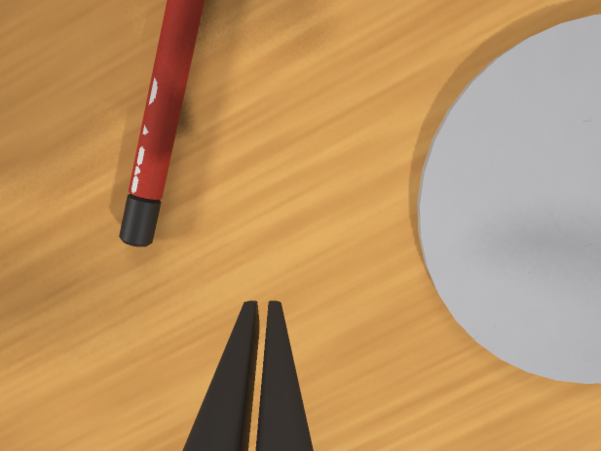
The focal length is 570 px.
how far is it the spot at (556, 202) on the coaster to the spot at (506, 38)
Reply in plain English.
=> As the crow flies, the spot at (556, 202) on the coaster to the spot at (506, 38) is 0.04 m.
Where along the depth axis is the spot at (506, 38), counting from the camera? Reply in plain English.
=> The spot at (506, 38) sits 0.131 m from the camera.
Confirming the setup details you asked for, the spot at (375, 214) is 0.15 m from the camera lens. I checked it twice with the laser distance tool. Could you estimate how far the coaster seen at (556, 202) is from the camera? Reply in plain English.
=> The distance from the camera to the coaster seen at (556, 202) is 0.143 m.
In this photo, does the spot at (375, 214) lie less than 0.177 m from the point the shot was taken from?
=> yes
